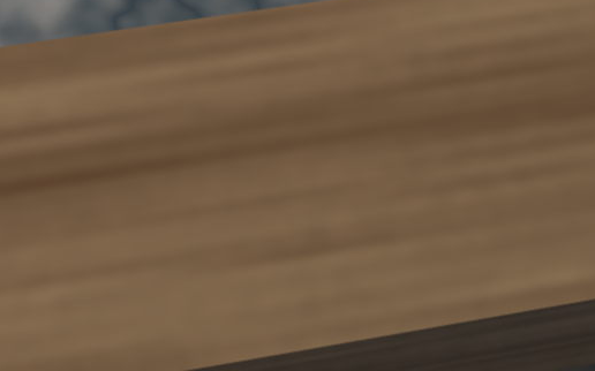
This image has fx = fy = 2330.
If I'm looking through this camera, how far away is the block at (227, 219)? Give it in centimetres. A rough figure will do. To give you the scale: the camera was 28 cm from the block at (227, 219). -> 28 cm
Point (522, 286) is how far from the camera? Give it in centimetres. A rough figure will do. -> about 28 cm
